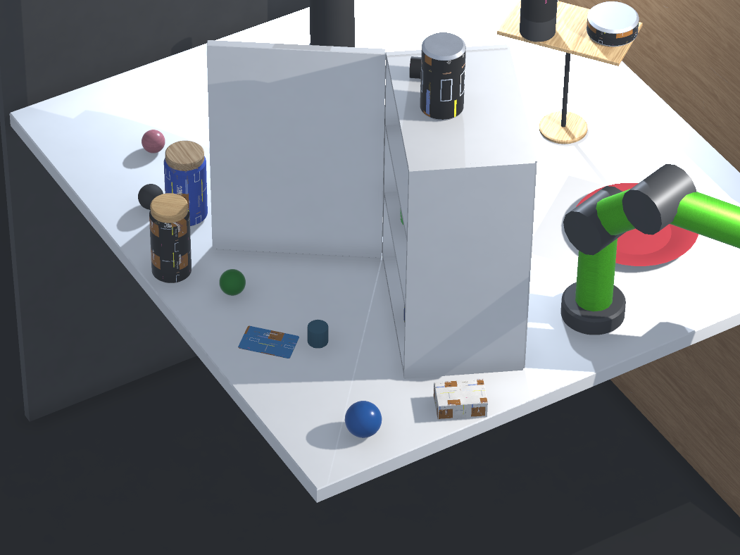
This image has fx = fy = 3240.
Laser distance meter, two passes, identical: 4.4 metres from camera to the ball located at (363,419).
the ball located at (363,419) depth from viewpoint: 4.4 metres
